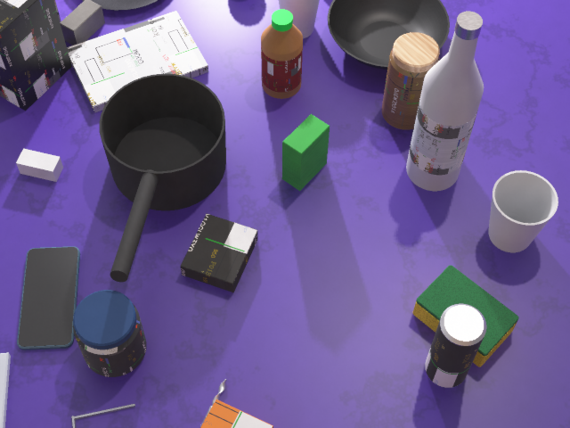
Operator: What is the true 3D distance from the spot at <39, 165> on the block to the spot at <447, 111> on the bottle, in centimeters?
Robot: 56.7
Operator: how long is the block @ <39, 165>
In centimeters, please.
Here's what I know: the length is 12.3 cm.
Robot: 12.3
